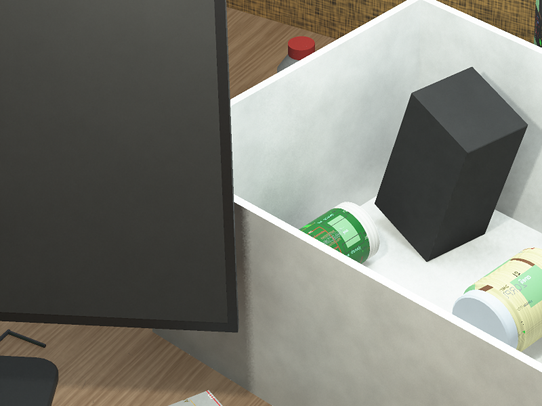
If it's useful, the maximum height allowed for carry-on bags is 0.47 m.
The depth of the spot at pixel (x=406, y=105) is 2.48 m.
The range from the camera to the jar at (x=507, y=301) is 2.23 m.
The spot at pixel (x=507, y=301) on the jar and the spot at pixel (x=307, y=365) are 0.21 m apart.
